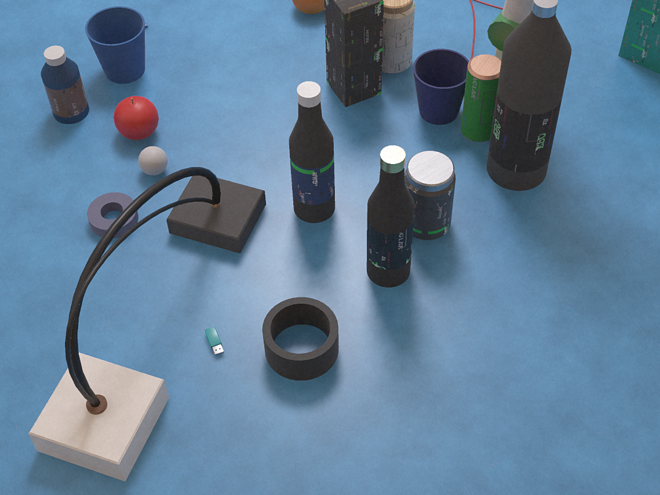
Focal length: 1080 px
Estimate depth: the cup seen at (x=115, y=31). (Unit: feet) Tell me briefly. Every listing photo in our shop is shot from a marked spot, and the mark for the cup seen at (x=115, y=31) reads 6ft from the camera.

Seen from the camera, the cup seen at (x=115, y=31) lies at a depth of 6ft.

